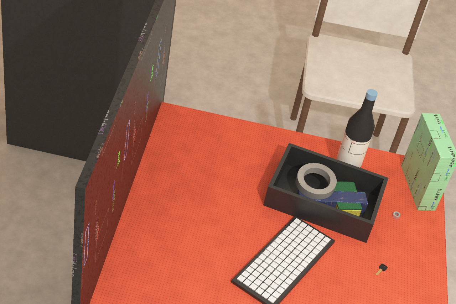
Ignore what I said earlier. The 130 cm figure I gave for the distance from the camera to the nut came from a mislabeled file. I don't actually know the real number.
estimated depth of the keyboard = 219 cm
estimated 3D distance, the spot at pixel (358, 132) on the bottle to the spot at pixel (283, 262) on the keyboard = 44 cm
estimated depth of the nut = 240 cm
